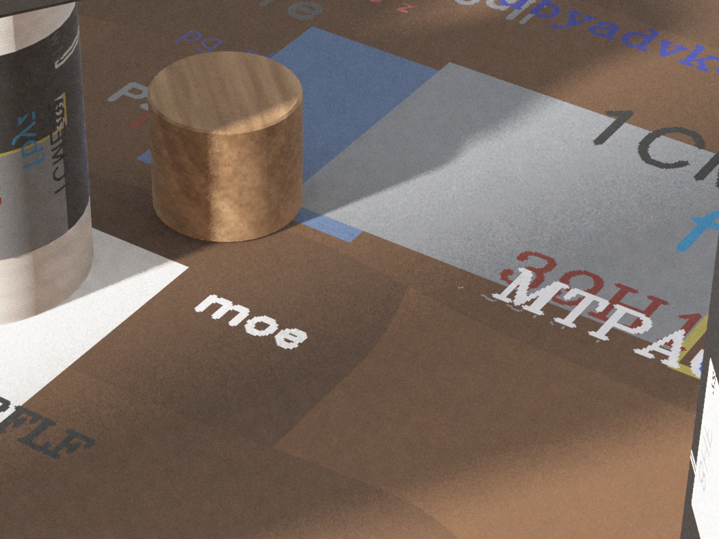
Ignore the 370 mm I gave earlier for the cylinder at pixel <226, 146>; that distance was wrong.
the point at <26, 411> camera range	428 mm
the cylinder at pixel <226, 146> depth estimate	456 mm
